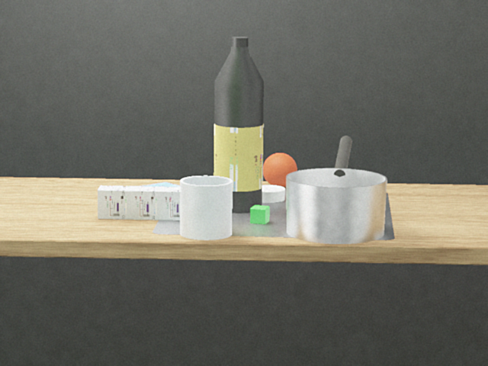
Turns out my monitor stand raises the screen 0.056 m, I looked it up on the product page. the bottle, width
Roughly 0.09 m
